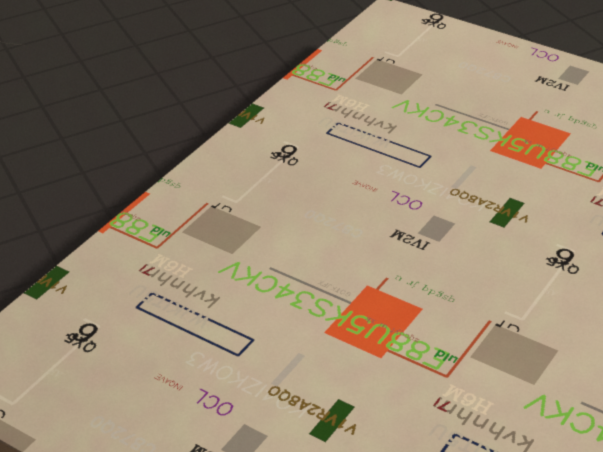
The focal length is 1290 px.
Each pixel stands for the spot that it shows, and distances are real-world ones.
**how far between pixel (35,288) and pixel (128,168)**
As the crow flies, pixel (35,288) to pixel (128,168) is 7.5 cm.

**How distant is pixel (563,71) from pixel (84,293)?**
The straight-line distance between pixel (84,293) and pixel (563,71) is 15.7 cm.

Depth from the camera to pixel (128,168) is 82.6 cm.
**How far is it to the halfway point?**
It works out to 41.3 cm.

